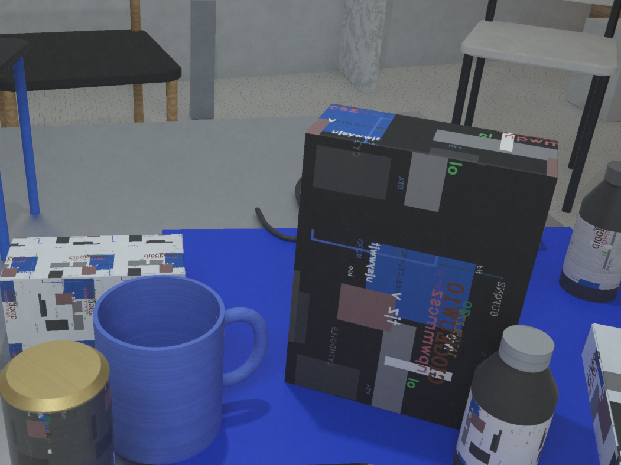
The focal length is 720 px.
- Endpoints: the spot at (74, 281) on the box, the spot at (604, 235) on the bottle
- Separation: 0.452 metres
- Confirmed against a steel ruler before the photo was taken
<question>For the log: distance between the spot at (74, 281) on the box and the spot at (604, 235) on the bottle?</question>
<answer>0.452 metres</answer>
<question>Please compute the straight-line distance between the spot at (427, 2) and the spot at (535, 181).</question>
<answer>3.196 metres</answer>
